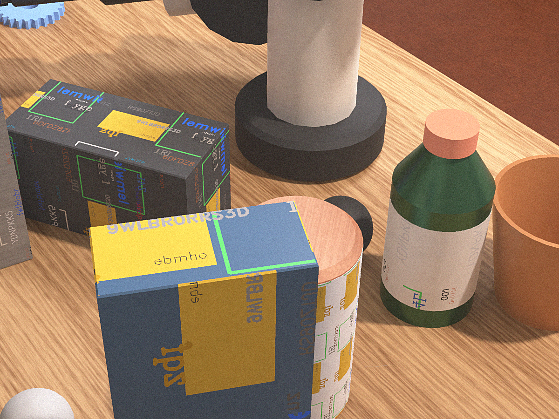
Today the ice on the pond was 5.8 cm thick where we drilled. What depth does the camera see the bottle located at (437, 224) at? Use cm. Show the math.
Physical size ≈ 5.8 cm
Endpoints: (388, 208), (488, 227)
Size in pixels = √((488 − 388)² + (227 − 208)²) = 102 px
Focal length ≈ 980 px
Distance = focal length × physical size ÷ size in pixels = 980 × 5.8 ÷ 102 = 55.7 cm
